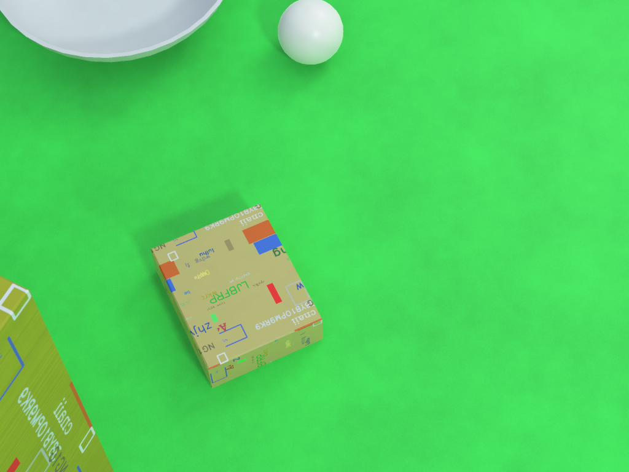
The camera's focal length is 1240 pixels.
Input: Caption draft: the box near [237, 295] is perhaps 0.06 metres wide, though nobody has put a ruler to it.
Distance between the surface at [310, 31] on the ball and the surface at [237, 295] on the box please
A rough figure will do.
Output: 0.19 metres
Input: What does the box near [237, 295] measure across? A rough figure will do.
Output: 0.07 metres
